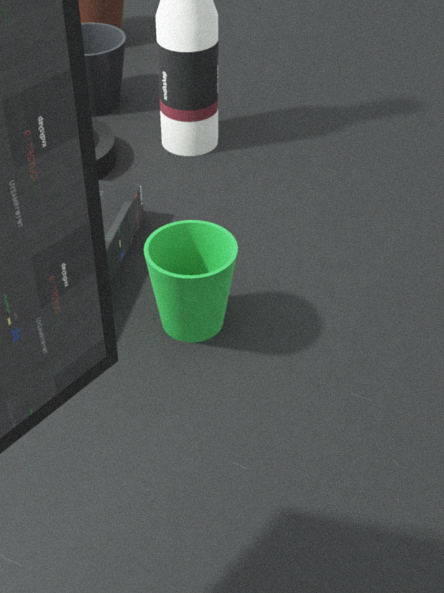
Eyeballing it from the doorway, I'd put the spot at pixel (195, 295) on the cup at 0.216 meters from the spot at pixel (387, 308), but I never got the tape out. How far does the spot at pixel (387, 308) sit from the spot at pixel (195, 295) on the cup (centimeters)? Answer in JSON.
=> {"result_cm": 17.4}
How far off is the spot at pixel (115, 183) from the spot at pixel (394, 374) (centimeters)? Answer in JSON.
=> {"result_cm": 30.8}
